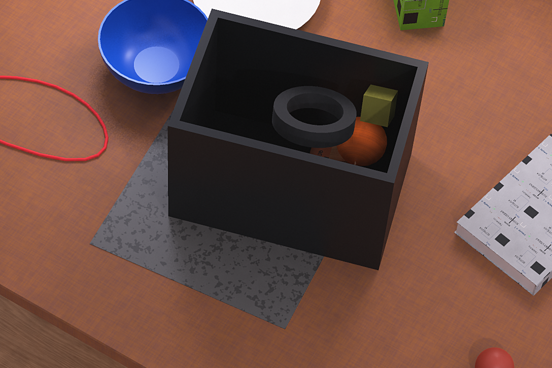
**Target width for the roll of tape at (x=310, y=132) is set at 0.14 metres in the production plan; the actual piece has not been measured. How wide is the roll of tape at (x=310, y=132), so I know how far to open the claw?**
The roll of tape at (x=310, y=132) has a width of 0.11 metres.

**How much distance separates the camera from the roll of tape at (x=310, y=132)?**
Measured from the camera, the roll of tape at (x=310, y=132) is 2.42 metres away.

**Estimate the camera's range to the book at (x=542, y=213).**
The depth of the book at (x=542, y=213) is 2.58 metres.

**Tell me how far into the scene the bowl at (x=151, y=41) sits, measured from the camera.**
The range from the camera to the bowl at (x=151, y=41) is 2.73 metres.

